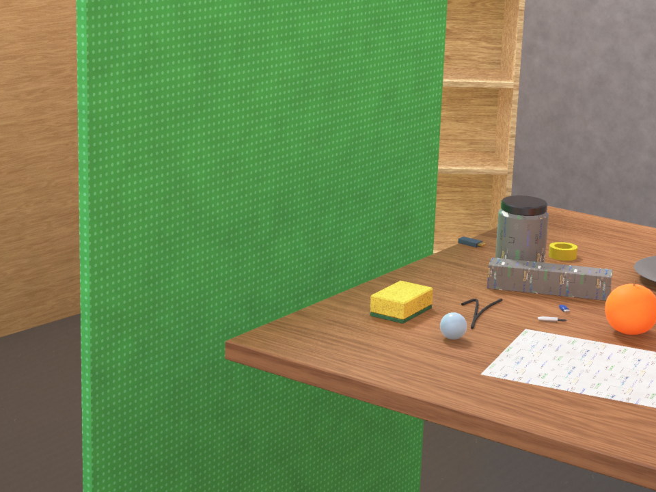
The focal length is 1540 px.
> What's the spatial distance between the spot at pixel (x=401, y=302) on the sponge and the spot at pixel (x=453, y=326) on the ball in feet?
0.4 feet
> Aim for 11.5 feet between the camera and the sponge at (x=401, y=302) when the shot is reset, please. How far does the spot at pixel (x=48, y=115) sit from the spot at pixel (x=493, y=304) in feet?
8.3 feet
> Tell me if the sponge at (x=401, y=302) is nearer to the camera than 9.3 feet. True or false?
true
